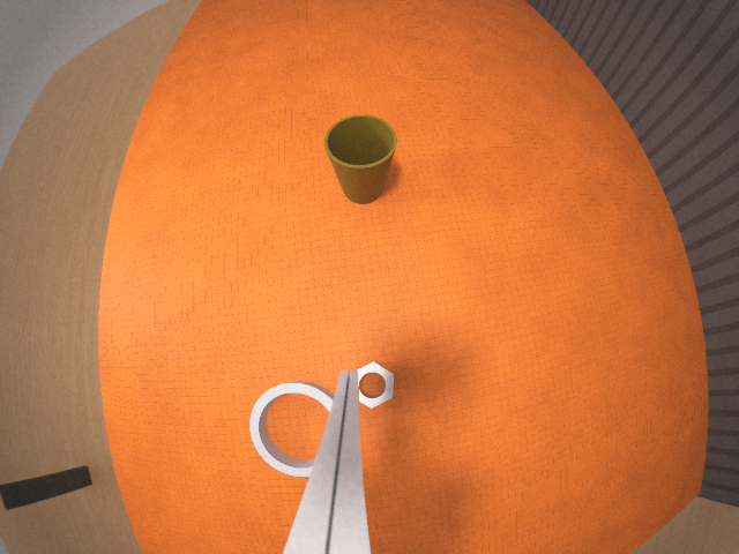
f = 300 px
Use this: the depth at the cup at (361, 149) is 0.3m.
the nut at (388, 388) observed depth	0.257m.
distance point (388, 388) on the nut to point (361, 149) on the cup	0.24m.
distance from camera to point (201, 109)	0.377m.
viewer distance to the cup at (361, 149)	0.3m.
